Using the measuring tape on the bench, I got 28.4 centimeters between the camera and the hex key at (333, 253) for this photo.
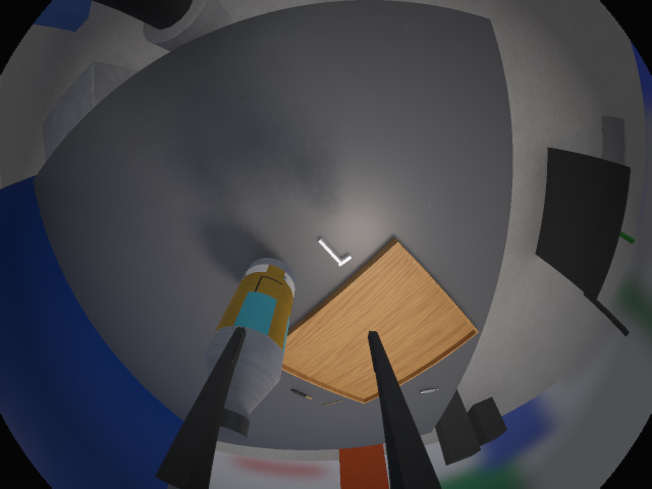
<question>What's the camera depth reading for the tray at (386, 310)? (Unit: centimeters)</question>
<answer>32.8</answer>
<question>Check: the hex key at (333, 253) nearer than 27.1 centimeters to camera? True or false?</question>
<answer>False</answer>
